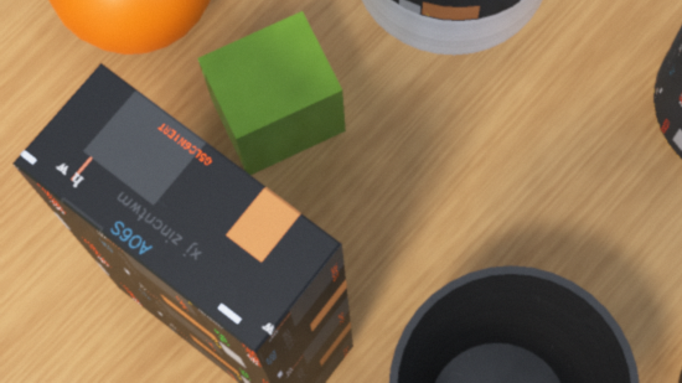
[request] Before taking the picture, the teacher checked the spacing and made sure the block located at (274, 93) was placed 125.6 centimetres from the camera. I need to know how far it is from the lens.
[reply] 125.6 centimetres
